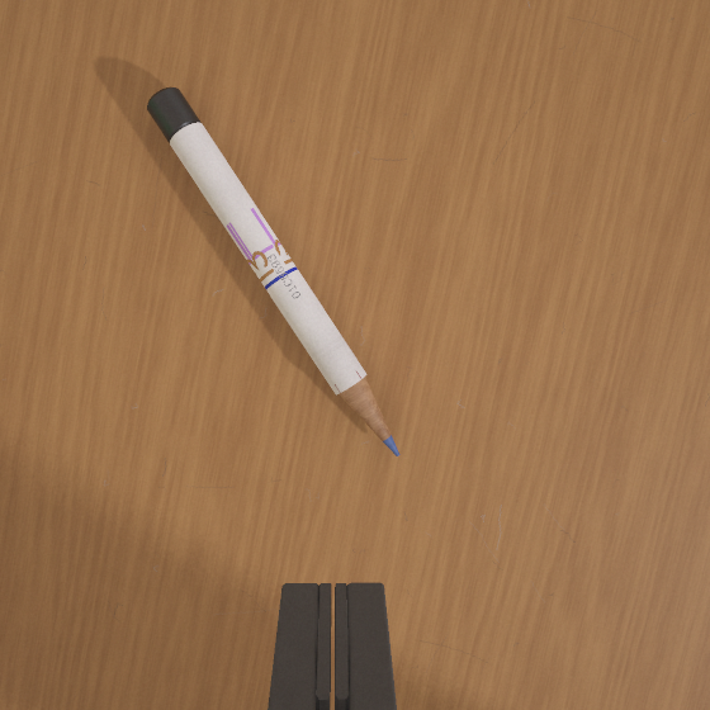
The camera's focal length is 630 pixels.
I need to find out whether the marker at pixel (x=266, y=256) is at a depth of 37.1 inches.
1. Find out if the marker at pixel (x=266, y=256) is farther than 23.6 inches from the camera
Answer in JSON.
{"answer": false}
